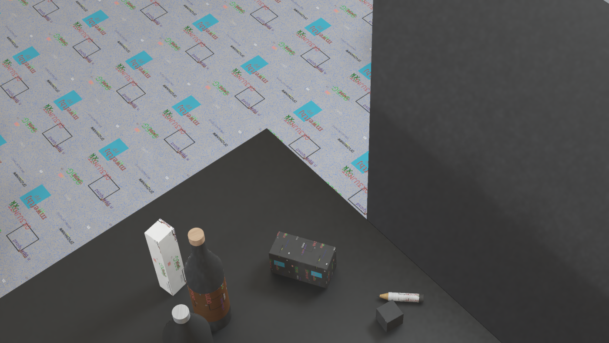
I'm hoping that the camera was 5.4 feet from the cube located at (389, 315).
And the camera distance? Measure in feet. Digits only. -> 6.3
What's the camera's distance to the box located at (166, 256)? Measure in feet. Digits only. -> 6.2
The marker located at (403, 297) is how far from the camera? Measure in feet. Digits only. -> 6.4
